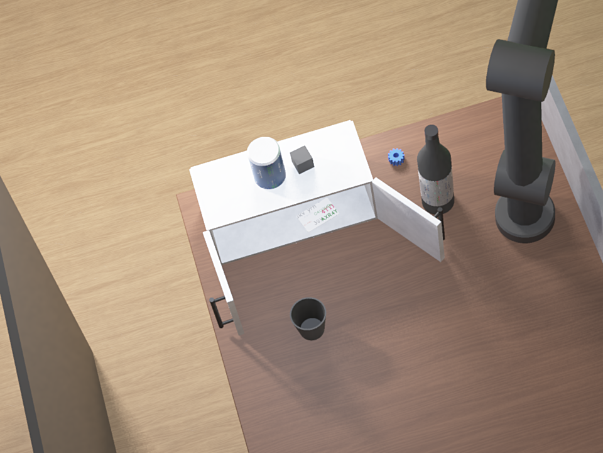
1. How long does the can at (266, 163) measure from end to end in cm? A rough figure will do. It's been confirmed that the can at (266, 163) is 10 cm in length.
10 cm.
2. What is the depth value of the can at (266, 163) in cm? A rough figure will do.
Roughly 304 cm.
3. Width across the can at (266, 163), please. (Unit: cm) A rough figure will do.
Roughly 6 cm.
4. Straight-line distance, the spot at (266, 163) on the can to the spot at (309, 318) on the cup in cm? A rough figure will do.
Roughly 30 cm.
